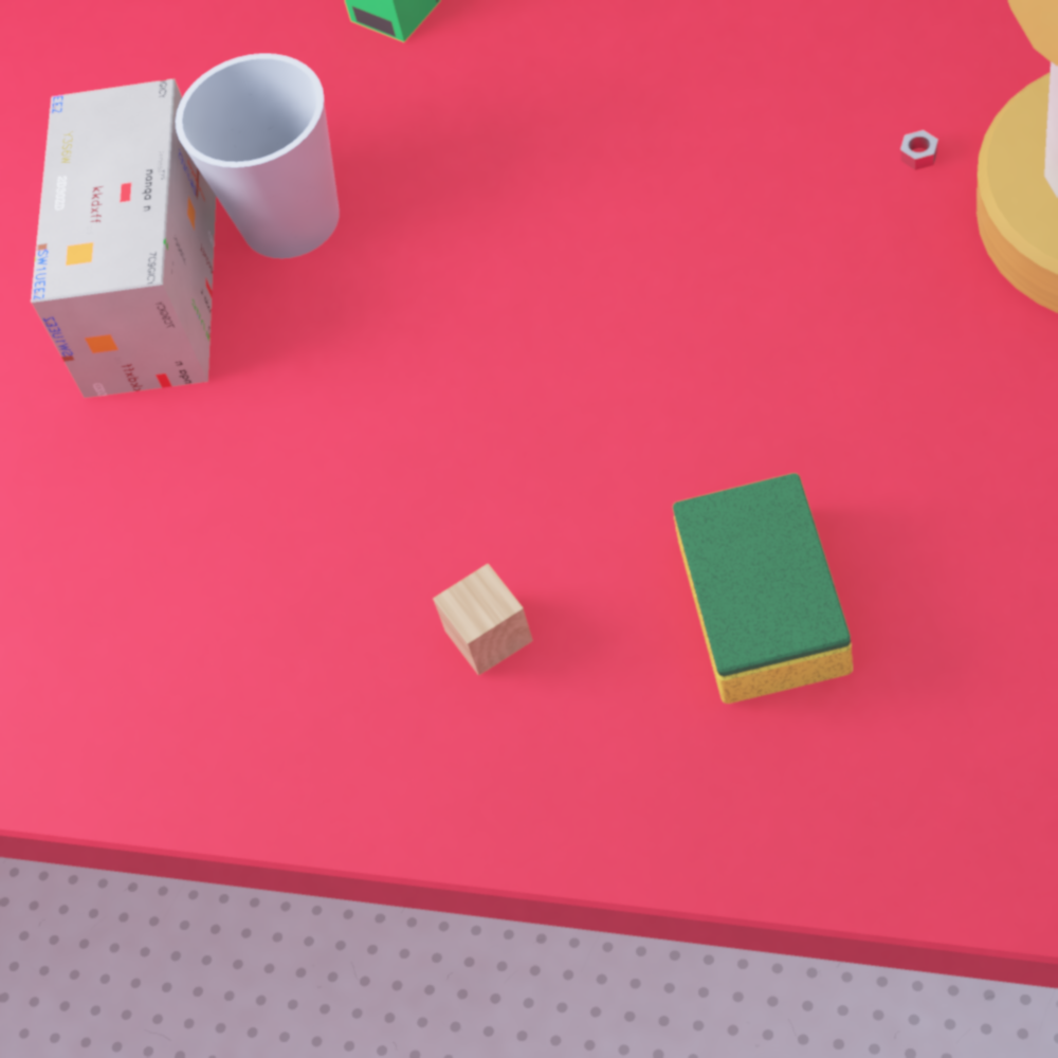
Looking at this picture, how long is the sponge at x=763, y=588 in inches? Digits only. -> 3.6
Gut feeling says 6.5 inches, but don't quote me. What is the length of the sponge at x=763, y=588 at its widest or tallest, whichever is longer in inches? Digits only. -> 3.6
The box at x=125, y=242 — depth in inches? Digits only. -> 40.1
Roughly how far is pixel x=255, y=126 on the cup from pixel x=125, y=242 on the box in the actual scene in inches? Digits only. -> 4.5
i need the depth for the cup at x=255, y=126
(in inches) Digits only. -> 43.1
